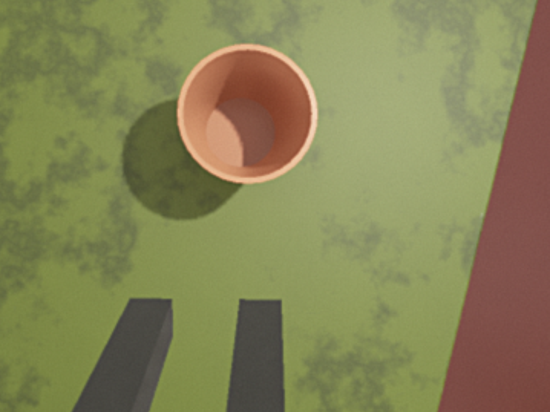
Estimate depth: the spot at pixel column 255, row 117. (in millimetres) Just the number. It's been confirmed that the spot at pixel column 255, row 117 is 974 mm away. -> 974
